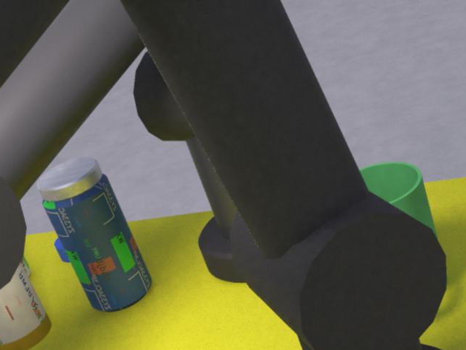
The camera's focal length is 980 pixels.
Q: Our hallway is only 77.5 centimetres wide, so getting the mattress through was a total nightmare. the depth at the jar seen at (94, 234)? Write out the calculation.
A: True size ≈ 6.5 cm
Endpoints: (64, 249), (125, 221)
Size in the image = √((125 - 64)² + (249 - 221)²) = 67 px
Depth = focal length · true size / size in the image = 980 · 6.5 / 67 = 95.1 cm
